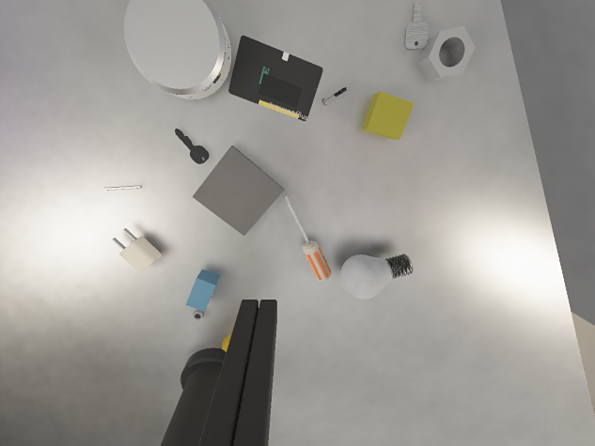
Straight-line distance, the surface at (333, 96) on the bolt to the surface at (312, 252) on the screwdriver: 171 millimeters.
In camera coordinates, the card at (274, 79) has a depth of 254 millimeters.
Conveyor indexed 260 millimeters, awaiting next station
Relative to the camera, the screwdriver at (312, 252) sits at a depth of 296 millimeters.
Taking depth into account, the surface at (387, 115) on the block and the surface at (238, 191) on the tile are 176 millimeters apart.
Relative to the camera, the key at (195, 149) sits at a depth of 270 millimeters.
